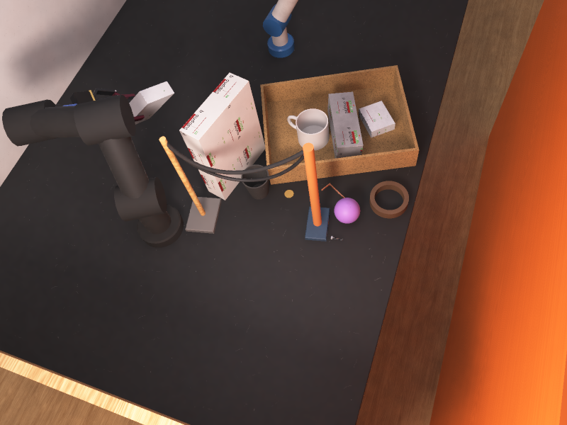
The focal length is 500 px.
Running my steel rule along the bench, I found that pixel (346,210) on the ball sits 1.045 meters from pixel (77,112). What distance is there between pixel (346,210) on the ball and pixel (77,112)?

1.045 meters

